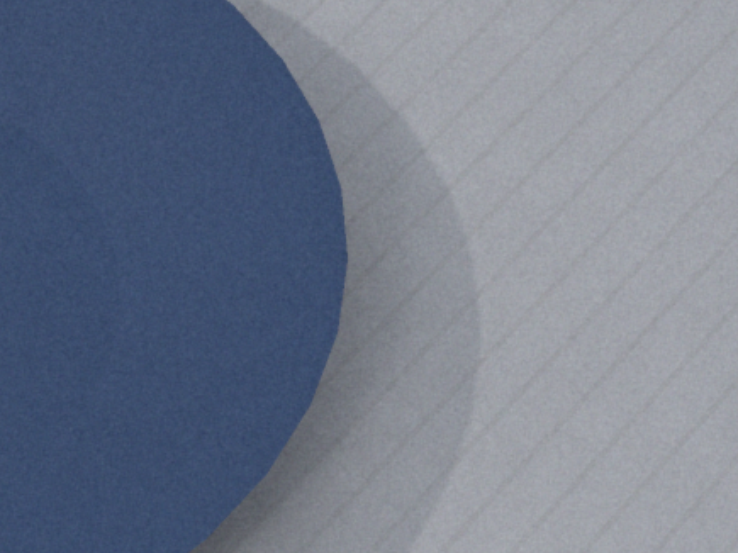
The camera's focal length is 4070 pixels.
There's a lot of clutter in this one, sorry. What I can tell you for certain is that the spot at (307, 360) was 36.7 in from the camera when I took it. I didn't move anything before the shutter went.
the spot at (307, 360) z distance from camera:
36.7 in.
